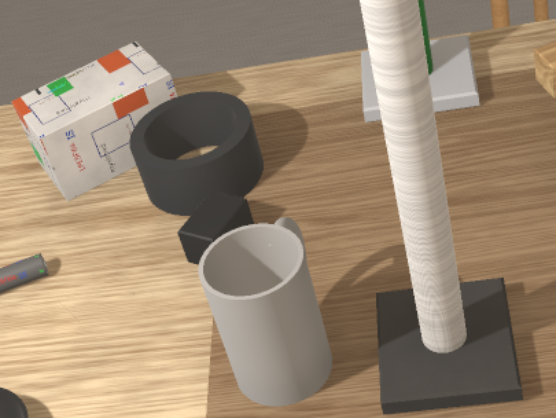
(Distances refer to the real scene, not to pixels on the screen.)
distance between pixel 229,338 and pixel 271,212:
19 centimeters
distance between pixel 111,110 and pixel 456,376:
38 centimeters
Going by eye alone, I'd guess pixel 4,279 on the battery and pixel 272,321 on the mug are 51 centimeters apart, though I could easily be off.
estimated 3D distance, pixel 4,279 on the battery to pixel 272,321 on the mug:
28 centimeters
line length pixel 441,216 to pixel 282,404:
17 centimeters
